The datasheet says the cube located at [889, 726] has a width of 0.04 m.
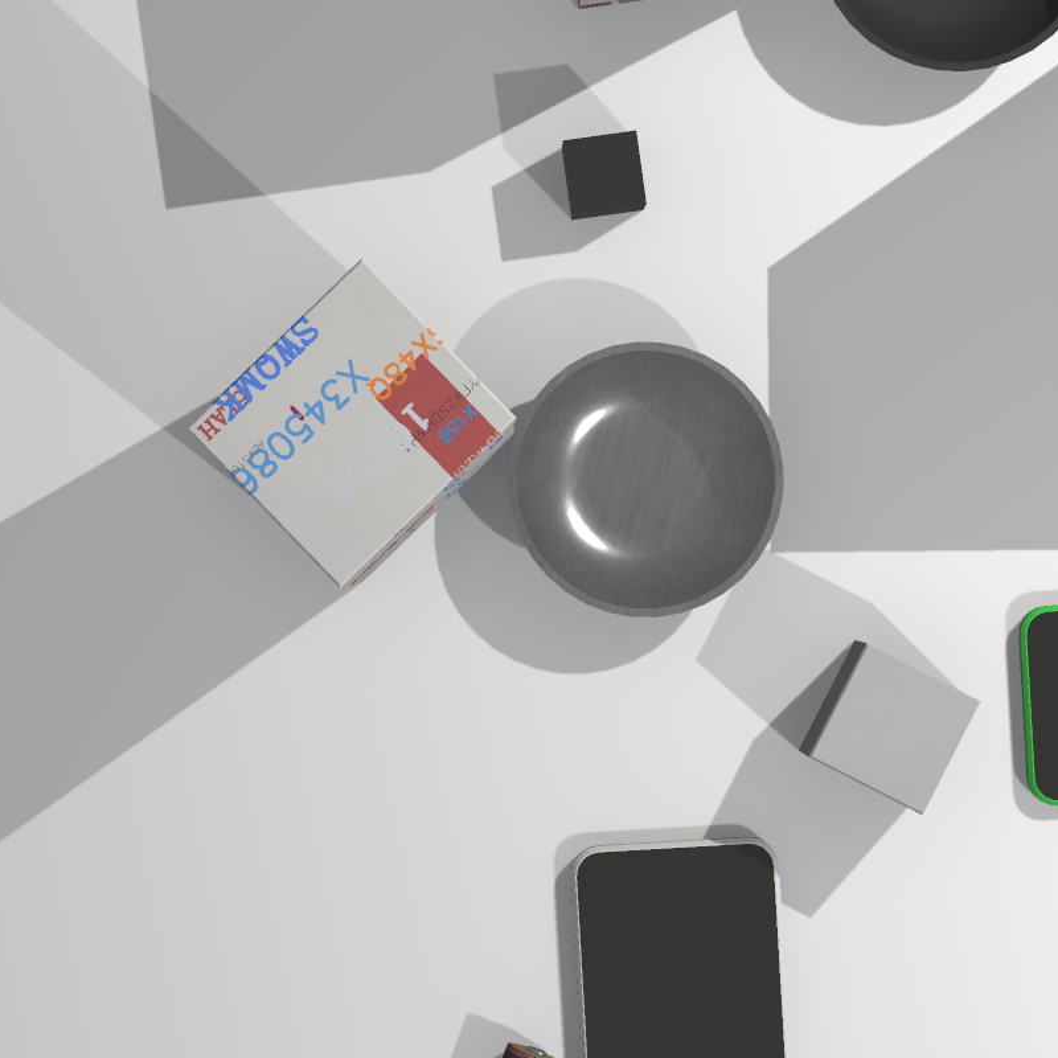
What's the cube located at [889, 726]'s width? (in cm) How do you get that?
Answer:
True size = 4.0 cm (given)
No estimate is needed, so the answer is 4.0 cm.
